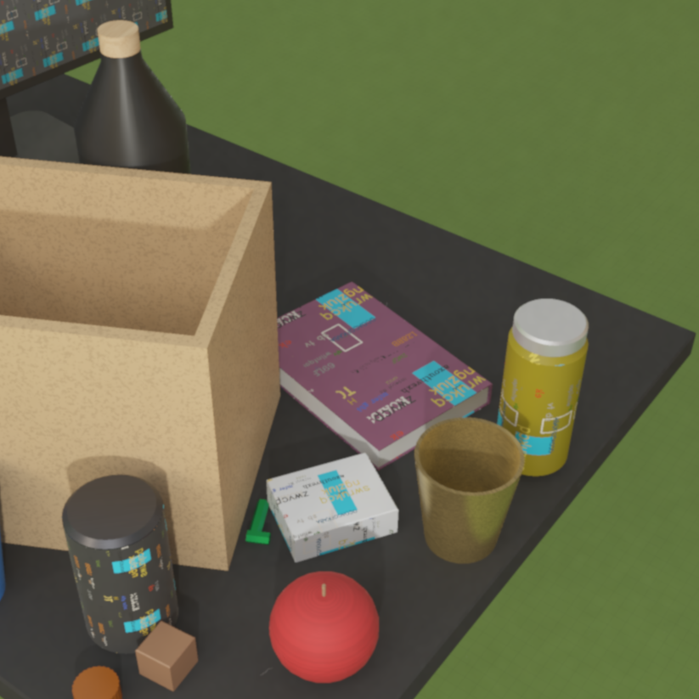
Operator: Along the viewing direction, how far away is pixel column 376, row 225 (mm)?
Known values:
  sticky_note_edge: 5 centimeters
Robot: Depth: 1239 mm.
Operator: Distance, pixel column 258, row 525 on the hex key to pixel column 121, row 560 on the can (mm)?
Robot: About 170 mm, straight-line.
